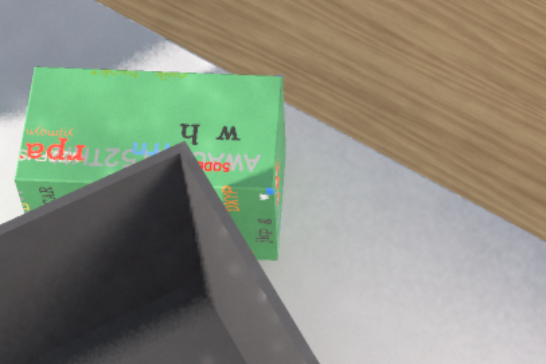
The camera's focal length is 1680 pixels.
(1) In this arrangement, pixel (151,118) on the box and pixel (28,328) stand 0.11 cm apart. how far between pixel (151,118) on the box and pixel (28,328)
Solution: About 0.113 meters, going by the photo. Is 0.11 cm a typo?
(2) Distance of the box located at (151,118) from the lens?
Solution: 0.806 meters
